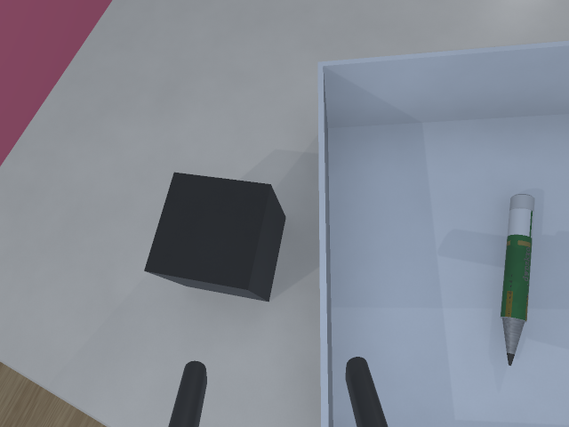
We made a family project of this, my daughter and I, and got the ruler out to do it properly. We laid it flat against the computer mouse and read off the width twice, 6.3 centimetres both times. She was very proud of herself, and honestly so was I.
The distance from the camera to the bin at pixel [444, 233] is 23.6 centimetres.
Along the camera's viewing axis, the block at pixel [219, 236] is 19.9 centimetres out.
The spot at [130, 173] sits 28.7 centimetres from the camera.
